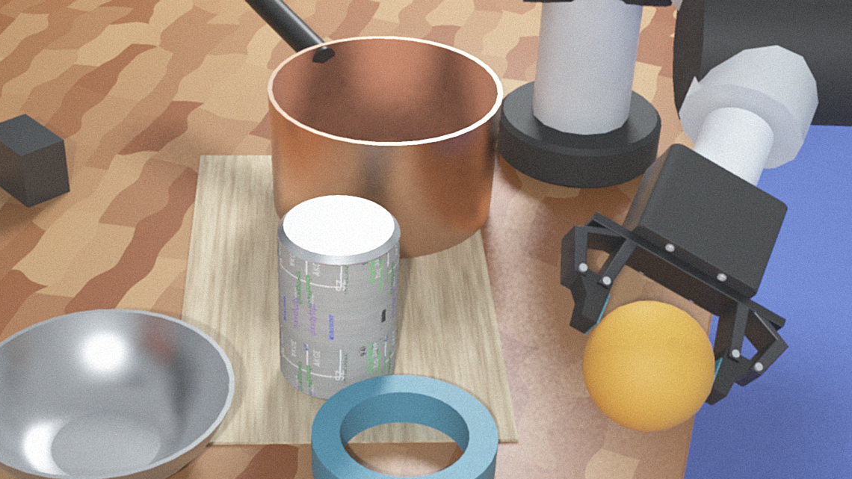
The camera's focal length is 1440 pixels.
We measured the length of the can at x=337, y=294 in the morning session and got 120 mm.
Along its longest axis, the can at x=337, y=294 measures 120 mm.
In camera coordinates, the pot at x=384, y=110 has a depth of 1145 mm.
